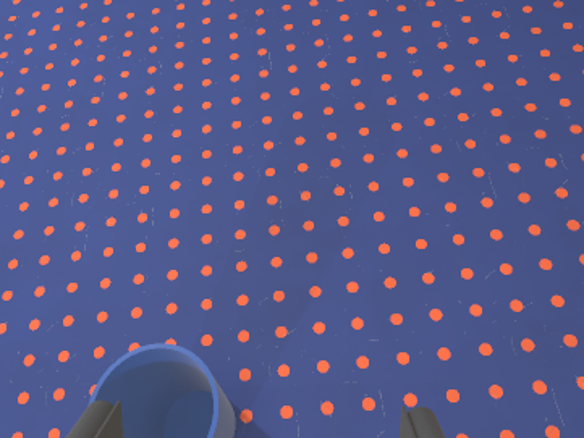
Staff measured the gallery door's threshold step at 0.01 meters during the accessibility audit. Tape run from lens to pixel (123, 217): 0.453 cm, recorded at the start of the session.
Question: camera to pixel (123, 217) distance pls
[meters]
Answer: I think there's been a mix-up: it looks like 0.453 meters, not 0.453 cm.

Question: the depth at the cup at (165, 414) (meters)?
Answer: 0.362 meters

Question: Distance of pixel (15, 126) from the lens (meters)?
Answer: 0.523 meters

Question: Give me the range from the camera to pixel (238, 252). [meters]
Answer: 0.421 meters

